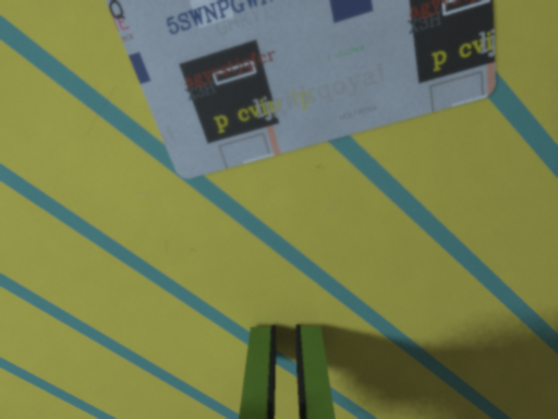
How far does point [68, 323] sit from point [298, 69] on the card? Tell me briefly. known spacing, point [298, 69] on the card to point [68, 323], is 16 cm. I get 16 cm.
